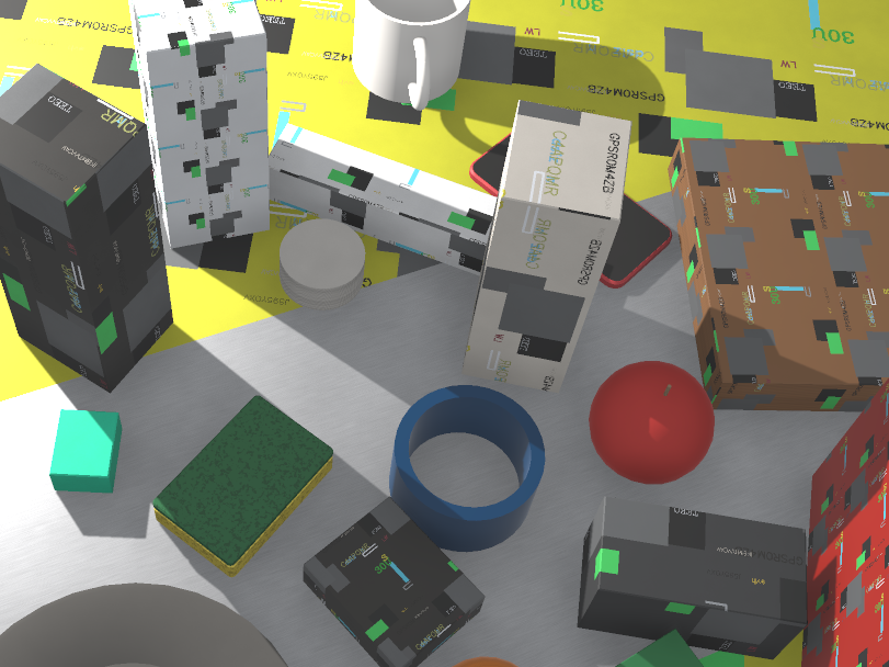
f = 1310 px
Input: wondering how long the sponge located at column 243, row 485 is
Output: The overall length of the sponge located at column 243, row 485 works out to 102 mm.
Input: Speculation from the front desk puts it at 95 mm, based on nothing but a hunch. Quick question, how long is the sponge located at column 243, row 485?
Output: The span of the sponge located at column 243, row 485 along its longest direction is 102 mm.
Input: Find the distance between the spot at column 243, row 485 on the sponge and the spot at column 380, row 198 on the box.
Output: From the spot at column 243, row 485 on the sponge to the spot at column 380, row 198 on the box it is 234 mm.
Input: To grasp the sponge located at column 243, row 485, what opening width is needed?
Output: The sponge located at column 243, row 485 has a width of 68 mm.
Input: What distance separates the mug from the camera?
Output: The camera depth at the mug is 963 mm.
